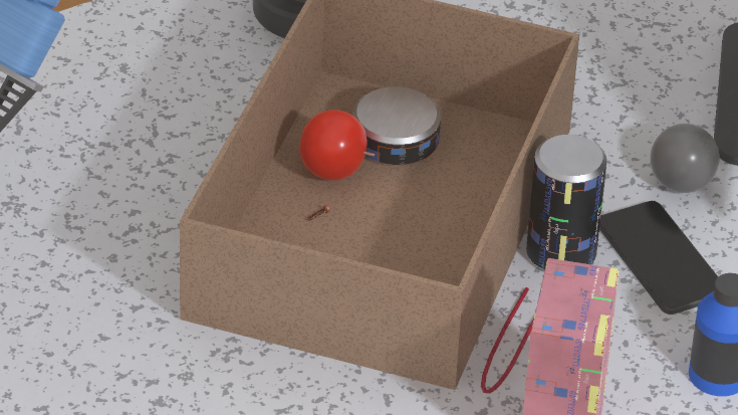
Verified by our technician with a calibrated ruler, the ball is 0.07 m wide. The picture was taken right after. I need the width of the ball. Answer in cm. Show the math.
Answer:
Physical size = 7.0 cm (given)
No estimate is needed, so the answer is 7.0 cm.
